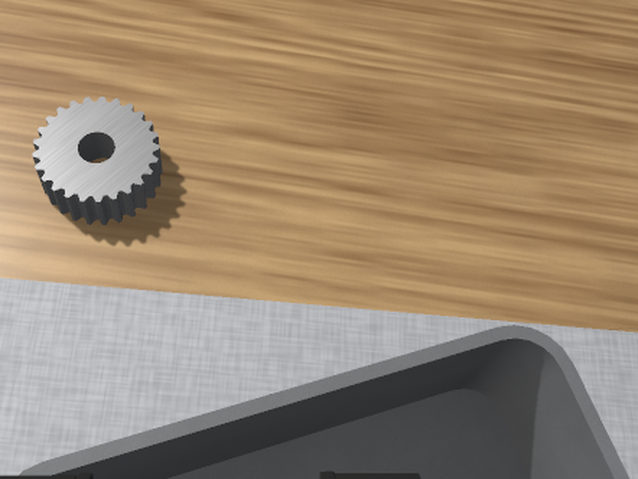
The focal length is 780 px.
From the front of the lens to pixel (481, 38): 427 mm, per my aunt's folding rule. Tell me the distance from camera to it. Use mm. 427 mm
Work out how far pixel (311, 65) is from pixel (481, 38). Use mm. 94 mm
